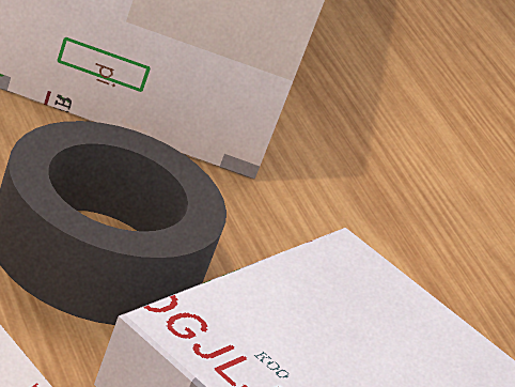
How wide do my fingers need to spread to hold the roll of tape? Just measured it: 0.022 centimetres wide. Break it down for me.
0.022 centimetres can't be right, so I'll go by the picture.
Distance ≈ 40.5 cm
Edges: (1, 184), (210, 262)
Apparent span = sqrt((210 - 1)^2 + (262 - 184)^2) = 223 px
Focal length ≈ 1870 px
True span = distance * apparent span / focal length = 40.5 * 223 / 1870 = 4.8 cm
